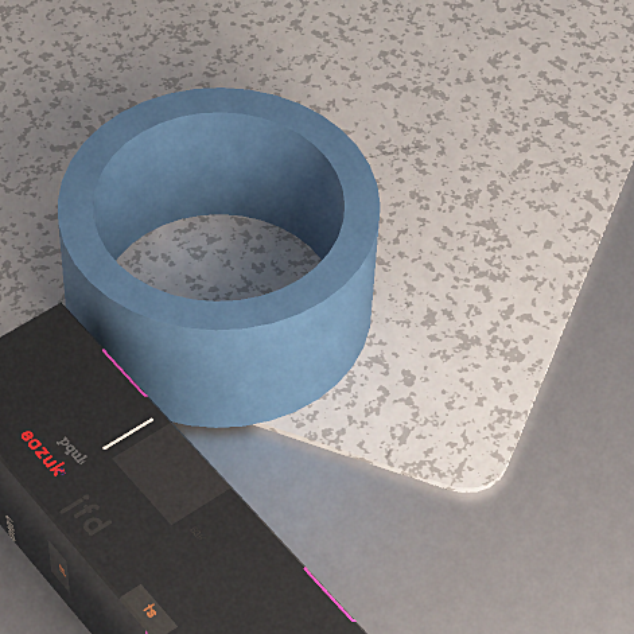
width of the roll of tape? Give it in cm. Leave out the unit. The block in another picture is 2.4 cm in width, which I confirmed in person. 9.3
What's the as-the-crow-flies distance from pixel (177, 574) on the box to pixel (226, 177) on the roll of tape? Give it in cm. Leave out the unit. 16.6
